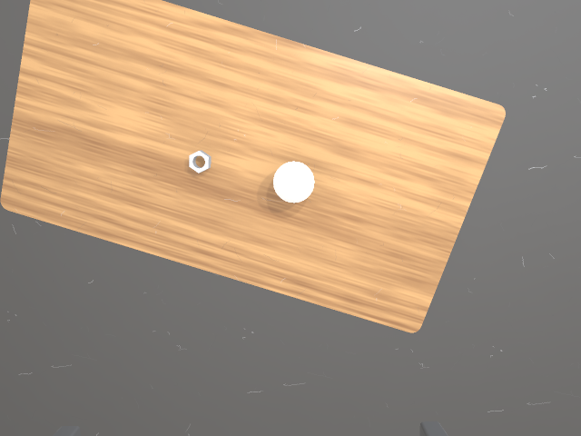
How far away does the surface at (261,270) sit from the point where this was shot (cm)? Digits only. 43.1
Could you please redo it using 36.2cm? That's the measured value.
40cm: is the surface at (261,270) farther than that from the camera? No.
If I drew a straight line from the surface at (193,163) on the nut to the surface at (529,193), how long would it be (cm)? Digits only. 28.2
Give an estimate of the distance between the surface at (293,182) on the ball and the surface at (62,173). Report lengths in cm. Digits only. 20.7
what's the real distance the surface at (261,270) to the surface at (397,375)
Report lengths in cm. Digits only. 16
